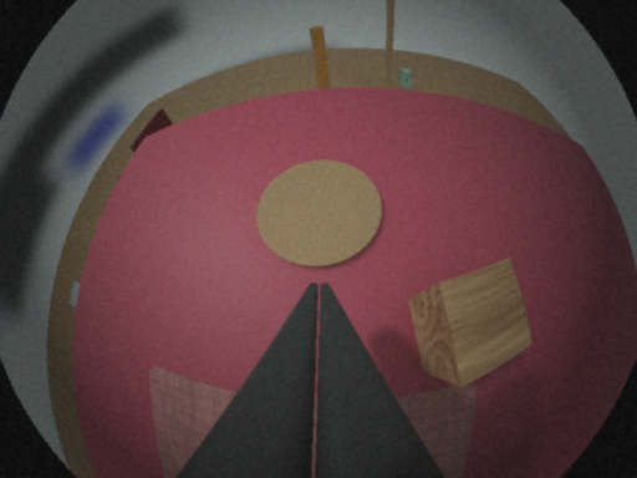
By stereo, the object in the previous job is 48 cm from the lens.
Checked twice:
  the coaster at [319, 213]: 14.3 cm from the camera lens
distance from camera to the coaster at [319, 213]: 14.3 cm.
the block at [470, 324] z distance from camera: 6.5 cm.
